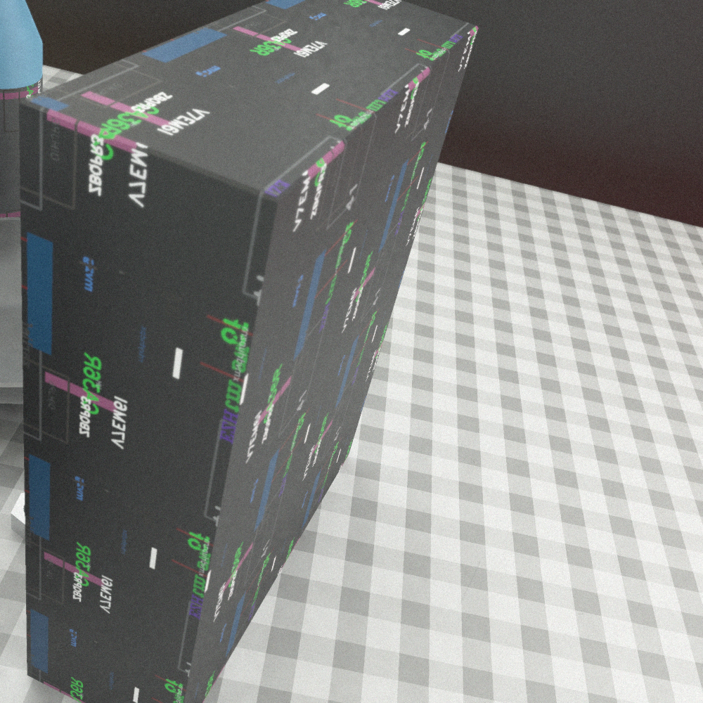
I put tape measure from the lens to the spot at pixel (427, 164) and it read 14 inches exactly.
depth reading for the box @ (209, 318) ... 8.5 inches
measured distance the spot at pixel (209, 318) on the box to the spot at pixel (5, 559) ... 9.2 inches
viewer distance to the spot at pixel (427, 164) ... 14 inches
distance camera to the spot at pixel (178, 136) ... 8 inches
